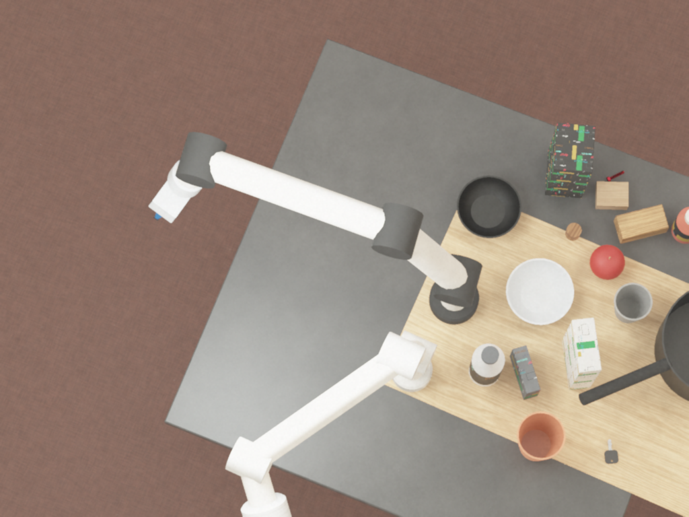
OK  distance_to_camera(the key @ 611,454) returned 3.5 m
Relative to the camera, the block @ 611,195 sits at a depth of 3.58 m.
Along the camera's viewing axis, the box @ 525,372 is 3.47 m out.
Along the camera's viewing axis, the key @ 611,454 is 3.5 m out.
